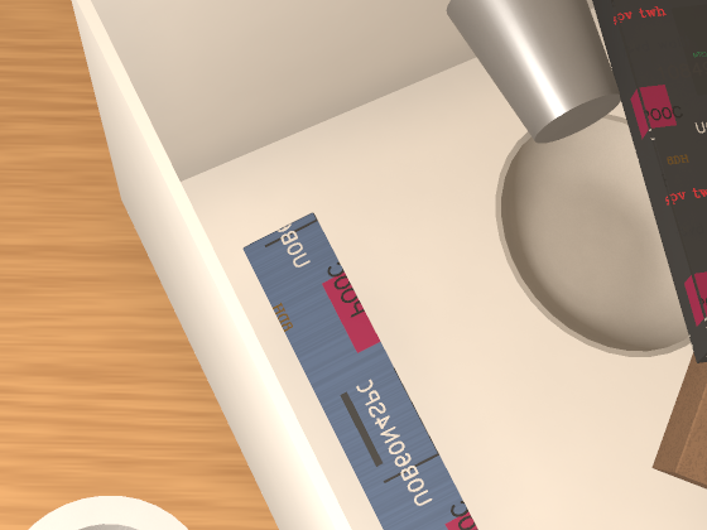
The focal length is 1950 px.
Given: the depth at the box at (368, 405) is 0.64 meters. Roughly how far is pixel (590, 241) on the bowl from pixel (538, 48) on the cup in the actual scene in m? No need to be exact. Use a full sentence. Taking depth into account, pixel (590, 241) on the bowl and pixel (538, 48) on the cup are 0.08 meters apart.
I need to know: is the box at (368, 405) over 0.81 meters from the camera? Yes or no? no
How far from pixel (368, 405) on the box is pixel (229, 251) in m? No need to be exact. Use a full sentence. The straight-line distance between pixel (368, 405) on the box and pixel (229, 251) is 0.12 meters.
